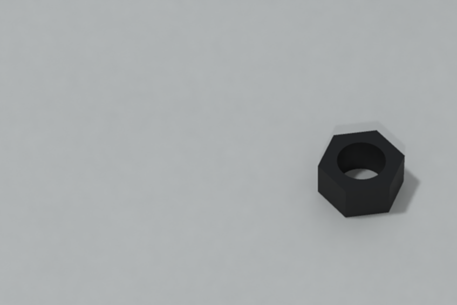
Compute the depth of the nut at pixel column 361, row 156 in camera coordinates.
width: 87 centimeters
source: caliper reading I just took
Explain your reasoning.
87 centimeters can't be right, so I'll go by the picture.
Real span ≈ 2.9 cm
Edges: (318, 178), (404, 168)
Apparent span = √((404 - 318)² + (178 - 168)²) = 87 px
Focal length ≈ 2290 px
Distance from the camera = focal length × real span / apparent span = 2290 × 2.9 / 87 = 76.3 cm
